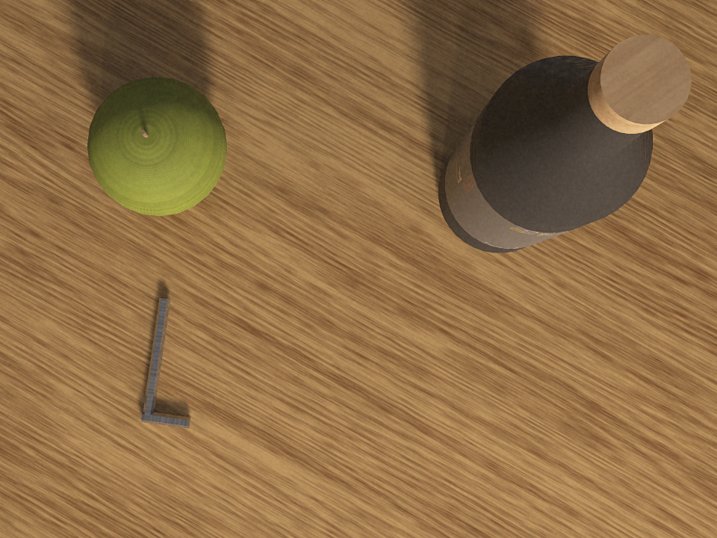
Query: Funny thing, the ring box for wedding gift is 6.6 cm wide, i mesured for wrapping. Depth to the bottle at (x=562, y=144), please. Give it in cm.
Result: Approximately 40.8 cm.
